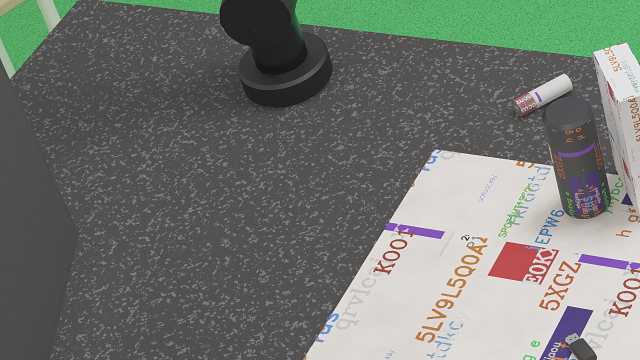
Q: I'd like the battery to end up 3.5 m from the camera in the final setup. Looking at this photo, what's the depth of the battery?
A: 2.24 m
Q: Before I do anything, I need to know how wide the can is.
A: 0.05 m
